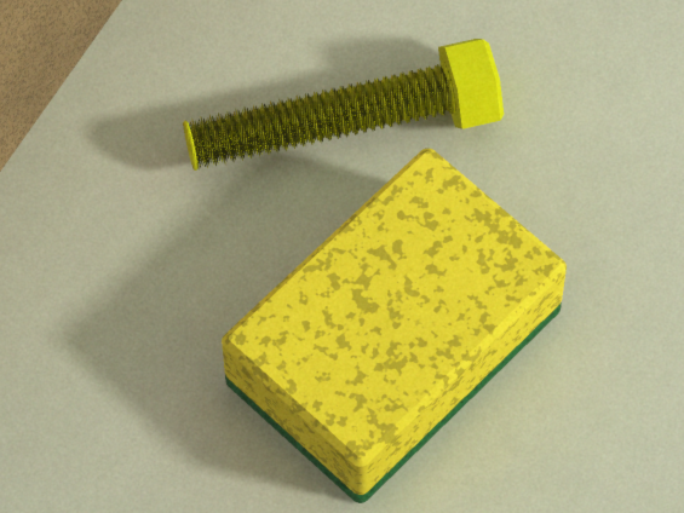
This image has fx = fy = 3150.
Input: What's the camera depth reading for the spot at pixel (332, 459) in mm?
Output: The spot at pixel (332, 459) sits about 891 mm away.
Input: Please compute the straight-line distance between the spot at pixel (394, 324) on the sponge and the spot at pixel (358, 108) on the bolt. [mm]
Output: Just about 78 mm.
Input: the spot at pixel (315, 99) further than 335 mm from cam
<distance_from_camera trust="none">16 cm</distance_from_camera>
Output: Yes
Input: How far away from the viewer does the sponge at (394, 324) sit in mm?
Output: The sponge at (394, 324) sits about 894 mm away.
